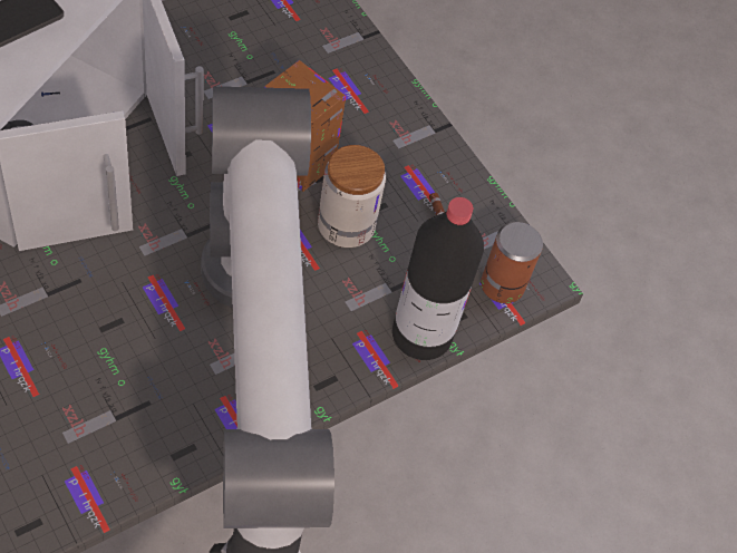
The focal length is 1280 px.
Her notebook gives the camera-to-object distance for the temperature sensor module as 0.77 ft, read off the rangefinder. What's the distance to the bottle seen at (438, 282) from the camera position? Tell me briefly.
About 5.4 ft.
